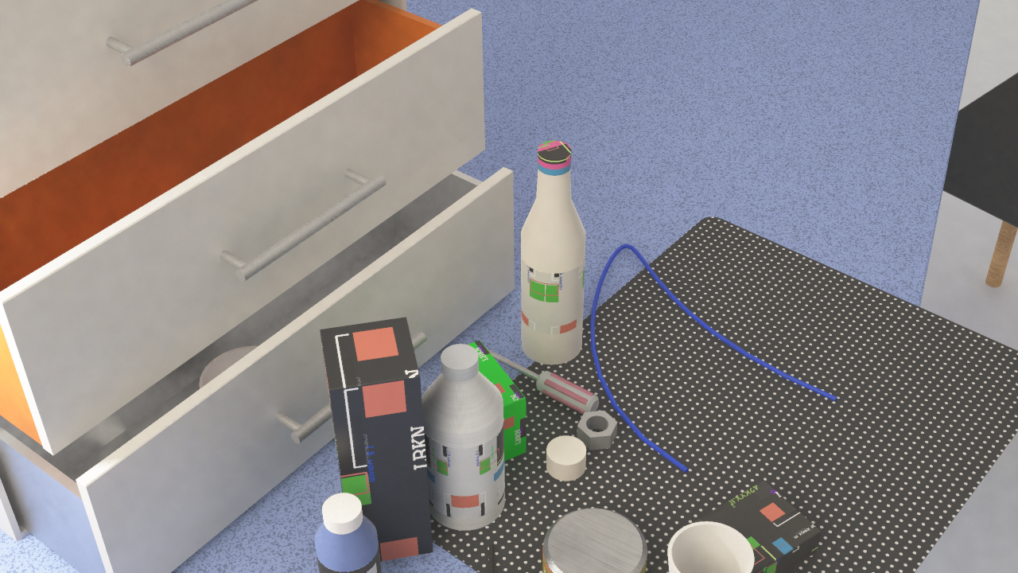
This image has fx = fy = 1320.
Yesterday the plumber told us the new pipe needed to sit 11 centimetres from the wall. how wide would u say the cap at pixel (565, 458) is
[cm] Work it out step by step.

Depth: about 116.8 cm
Endpoints: (546, 458), (585, 458)
Apparent size = 585 - 546 = 39 px
Real size = depth * apparent size / focal length = 116.8 * 39 / 1320 = 3.5 cm
